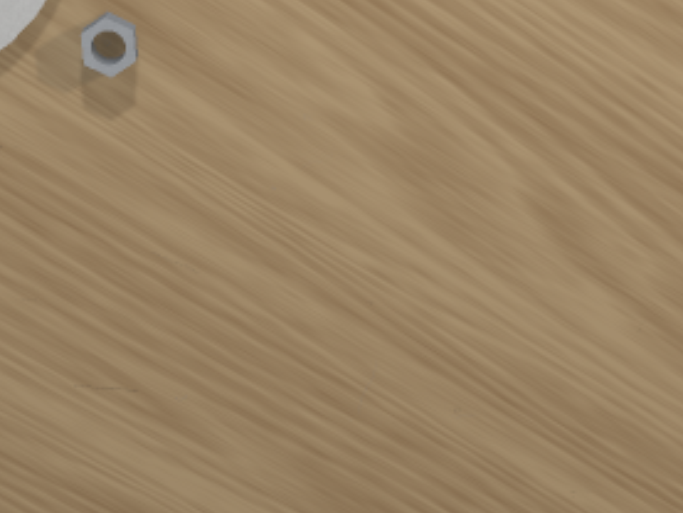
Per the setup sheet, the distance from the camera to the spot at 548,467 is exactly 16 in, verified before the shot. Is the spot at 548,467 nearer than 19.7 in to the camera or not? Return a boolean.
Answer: true
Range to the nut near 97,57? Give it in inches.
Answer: 13.8 in
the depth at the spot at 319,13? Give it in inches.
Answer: 13.9 in
